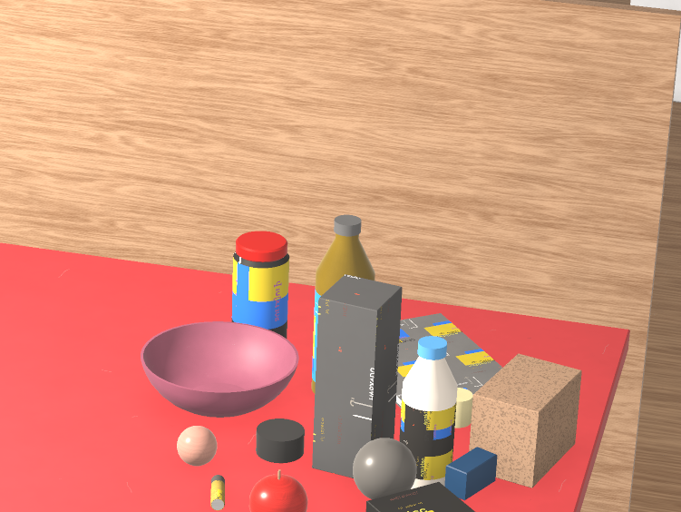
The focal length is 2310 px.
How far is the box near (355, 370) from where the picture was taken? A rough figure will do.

2.4 meters

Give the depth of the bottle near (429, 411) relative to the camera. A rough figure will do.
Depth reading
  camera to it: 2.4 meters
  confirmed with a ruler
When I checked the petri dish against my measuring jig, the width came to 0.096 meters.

2.4 meters

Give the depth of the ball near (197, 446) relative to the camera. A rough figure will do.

2.4 meters

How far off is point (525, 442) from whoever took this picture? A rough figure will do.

2.4 meters

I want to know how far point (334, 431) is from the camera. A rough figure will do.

2.4 meters

